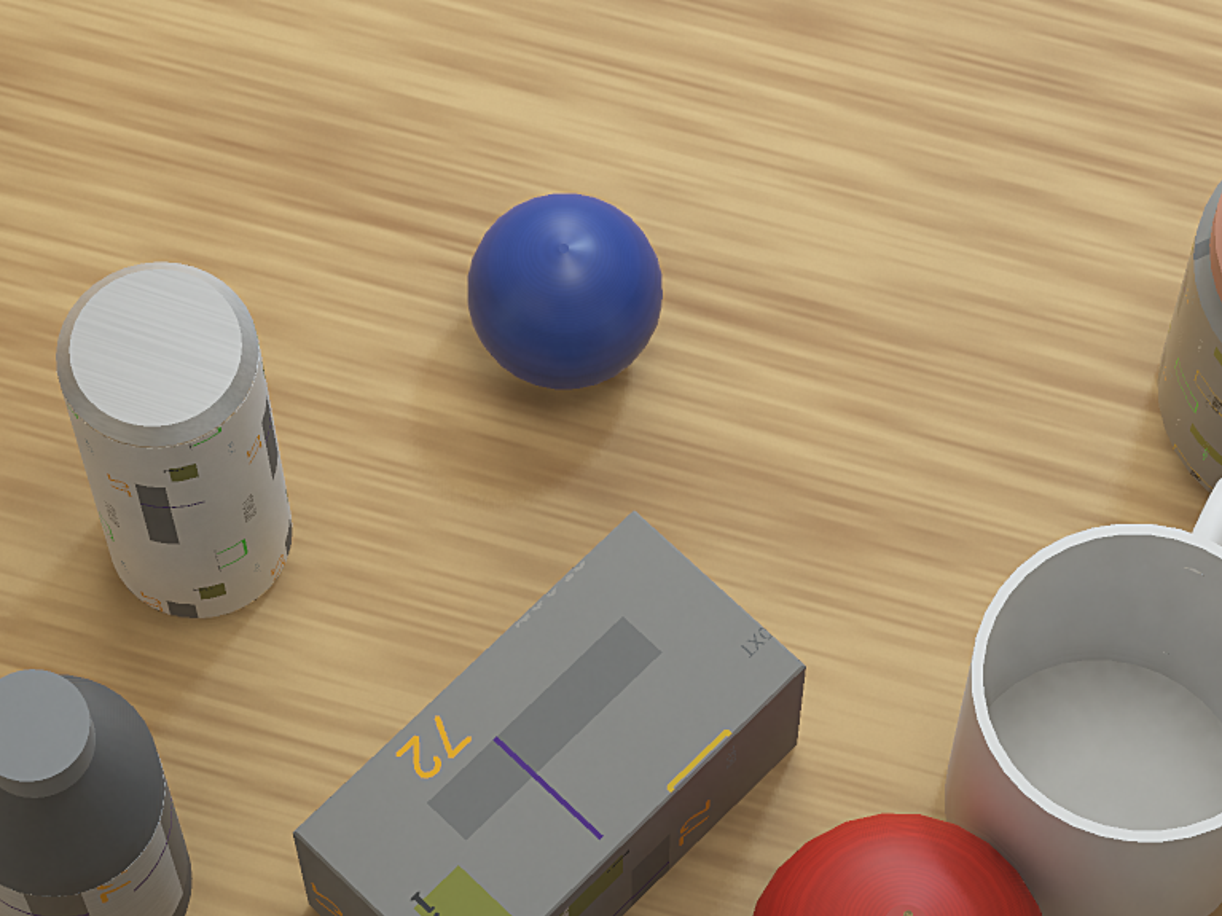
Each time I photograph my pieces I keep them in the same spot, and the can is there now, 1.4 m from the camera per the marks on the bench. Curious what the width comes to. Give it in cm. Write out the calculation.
Depth = 140.0 cm (given)
Endpoints: (85, 467), (272, 413)
Size in pixels = sqrt((272 - 85)^2 + (467 - 413)^2) = 195 px
Focal length: about 4320 px
Physical size = depth * size in pixels / focal length = 140.0 * 195 / 4320 = 6.3 cm
